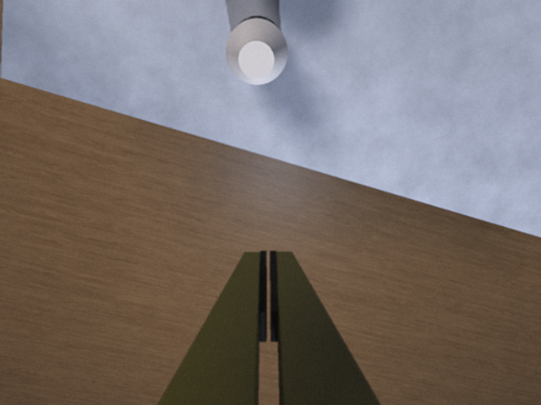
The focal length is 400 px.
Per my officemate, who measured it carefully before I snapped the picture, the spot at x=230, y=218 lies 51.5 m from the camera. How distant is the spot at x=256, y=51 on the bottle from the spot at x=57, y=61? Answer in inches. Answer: 11.8 in
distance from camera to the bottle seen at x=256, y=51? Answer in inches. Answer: 13.1 in
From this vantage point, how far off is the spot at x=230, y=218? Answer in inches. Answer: 51.5 m can't be right. It looks like about 51.5 in.
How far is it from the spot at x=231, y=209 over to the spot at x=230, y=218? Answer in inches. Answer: 1.2 in
